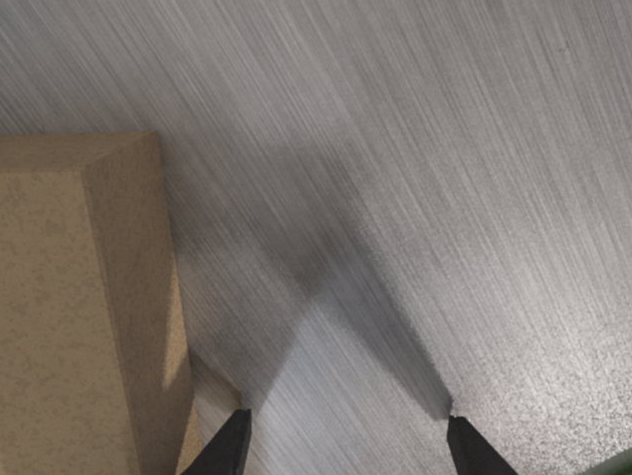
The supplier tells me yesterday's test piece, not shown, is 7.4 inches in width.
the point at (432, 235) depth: 5.8 inches
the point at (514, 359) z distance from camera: 6.4 inches
